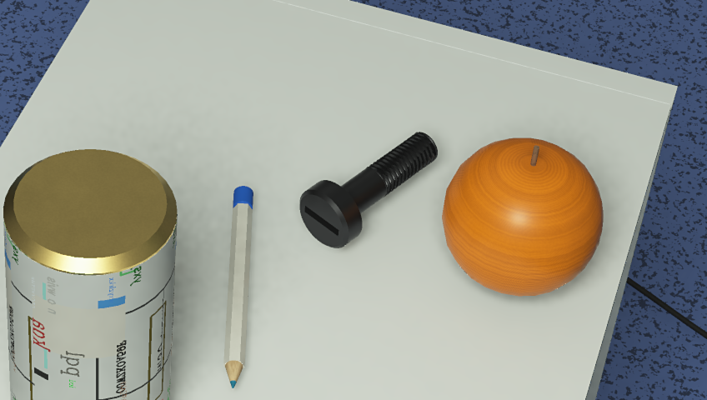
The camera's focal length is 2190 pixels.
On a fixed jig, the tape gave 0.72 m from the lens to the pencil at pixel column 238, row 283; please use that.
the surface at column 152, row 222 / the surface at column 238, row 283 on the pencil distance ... 0.105 m
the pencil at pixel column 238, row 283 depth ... 0.72 m
